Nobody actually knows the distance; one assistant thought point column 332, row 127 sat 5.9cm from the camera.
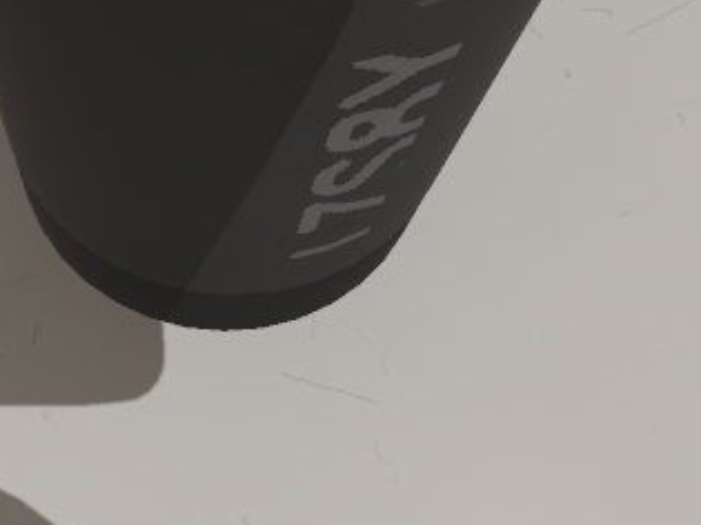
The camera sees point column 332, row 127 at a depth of 7.9cm.
